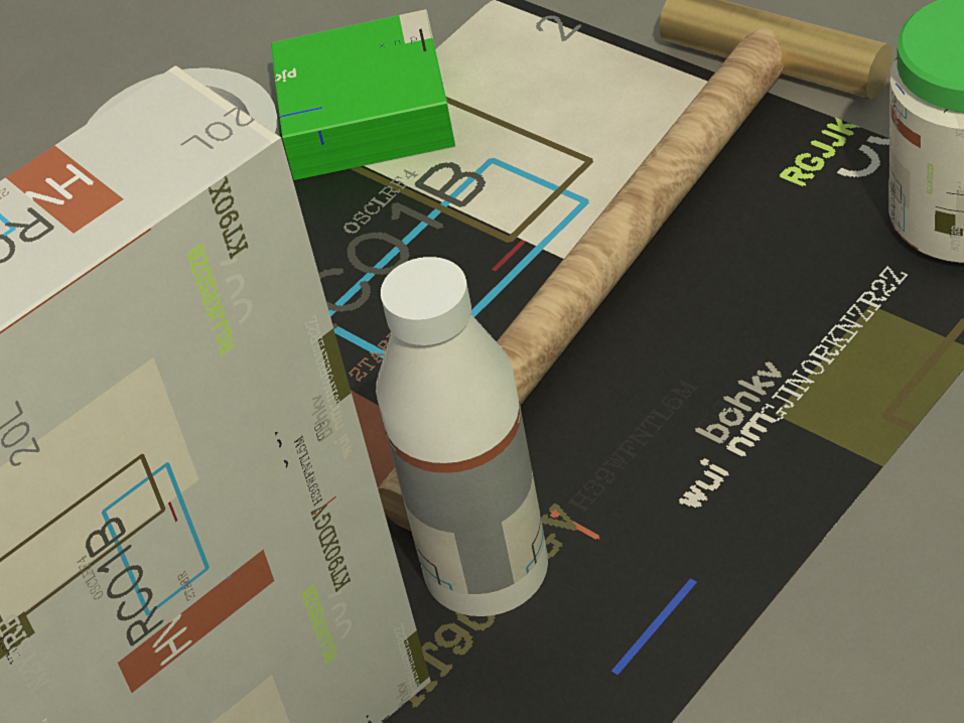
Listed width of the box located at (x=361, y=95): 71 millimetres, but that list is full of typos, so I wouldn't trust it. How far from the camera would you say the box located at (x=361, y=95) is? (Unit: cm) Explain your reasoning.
Physical span ~ 8.1 cm
Edges: (279, 112), (441, 77)
Span in pixels = sqrt((441 - 279)**2 + (112 - 77)**2) = 166 px
Focal length ~ 2010 px
Distance from the camera = focal length * physical span / span in pixels = 2010 * 8.1 / 166 = 98.1 cm
